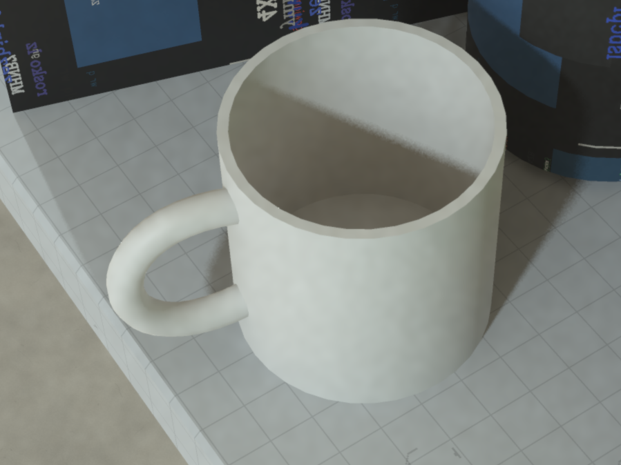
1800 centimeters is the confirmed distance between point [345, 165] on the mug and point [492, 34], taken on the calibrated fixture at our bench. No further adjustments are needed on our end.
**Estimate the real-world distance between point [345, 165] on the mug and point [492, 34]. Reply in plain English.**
It looks closer to 5.8 centimeters, so I'd double-check that 1800 centimeters.

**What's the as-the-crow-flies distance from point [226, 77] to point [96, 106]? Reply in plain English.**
Around 4.3 centimeters.

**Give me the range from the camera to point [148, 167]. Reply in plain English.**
Depth: 55.4 centimeters.

